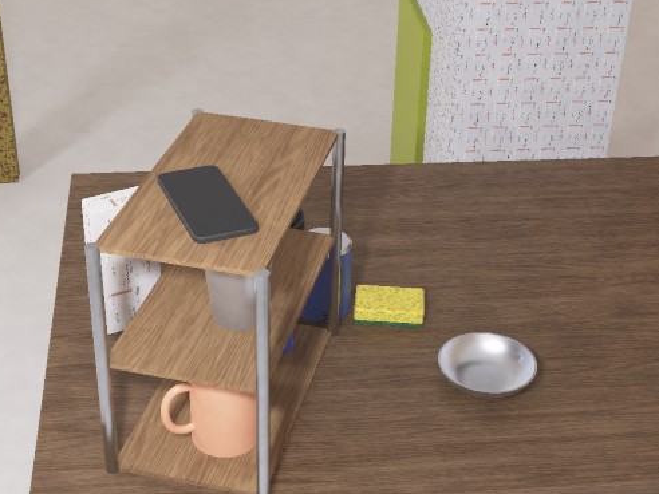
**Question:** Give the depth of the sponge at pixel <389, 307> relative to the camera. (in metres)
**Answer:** Roughly 1.64 m

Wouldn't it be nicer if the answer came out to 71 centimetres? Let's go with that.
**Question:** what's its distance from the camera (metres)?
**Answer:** Roughly 1.64 m

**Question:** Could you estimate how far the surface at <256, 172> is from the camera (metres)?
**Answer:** Roughly 1.38 m

